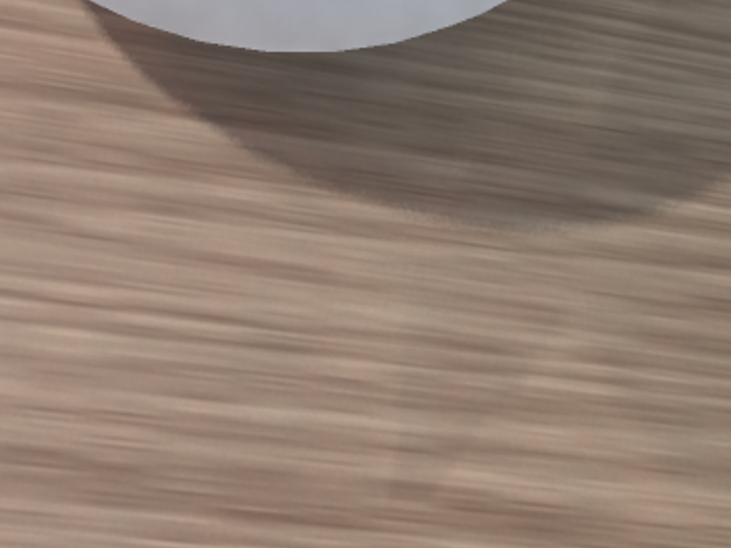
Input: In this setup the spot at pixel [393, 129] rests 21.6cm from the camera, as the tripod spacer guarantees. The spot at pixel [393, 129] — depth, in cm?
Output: 21.6
